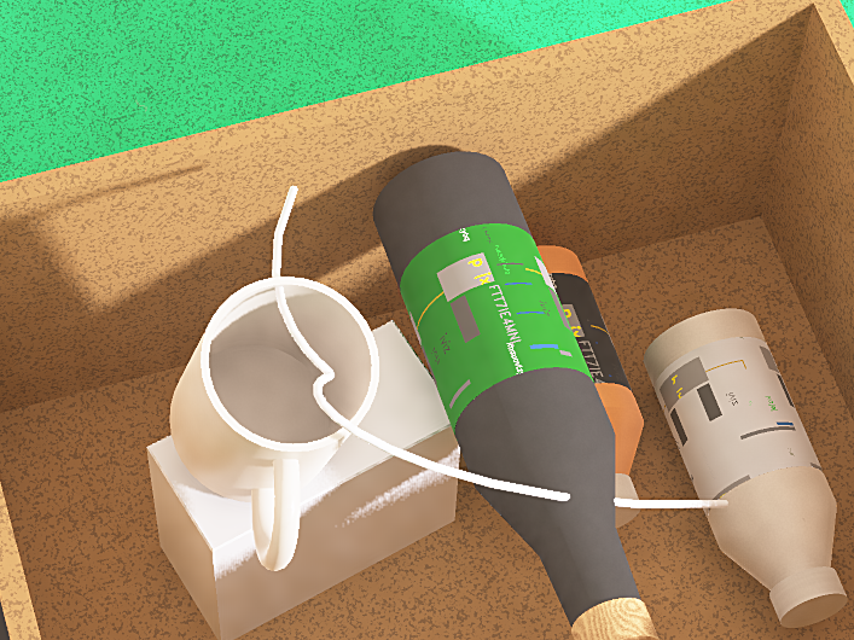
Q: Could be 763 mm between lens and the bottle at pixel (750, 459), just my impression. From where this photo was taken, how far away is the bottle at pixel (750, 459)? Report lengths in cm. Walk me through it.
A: Real span ≈ 5.2 cm
Opposite edges: (698, 493), (810, 446)
Span in the image = √((810 - 698)² + (493 - 446)²) = 121 px
Focal length ≈ 2690 px
Distance = focal length · real span / span in the image = 2690 · 5.2 / 121 = 115.6 cm
